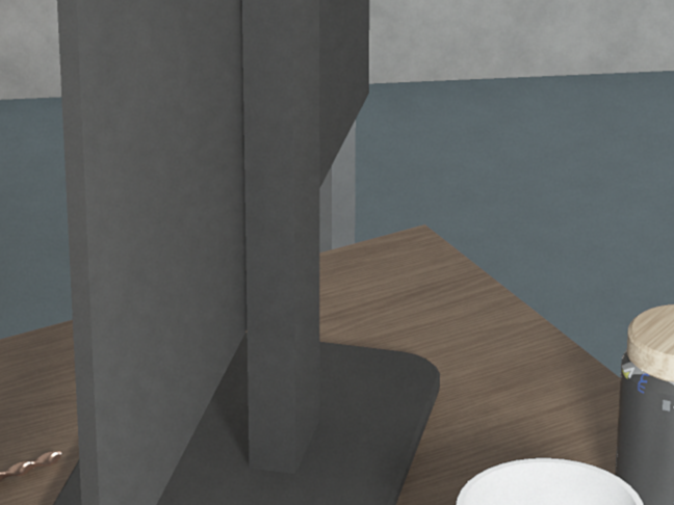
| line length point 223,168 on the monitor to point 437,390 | 25.4 centimeters |
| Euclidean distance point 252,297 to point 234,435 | 10.8 centimeters |
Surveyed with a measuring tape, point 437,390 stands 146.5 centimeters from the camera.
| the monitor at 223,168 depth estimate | 127.4 centimeters |
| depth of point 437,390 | 146.5 centimeters |
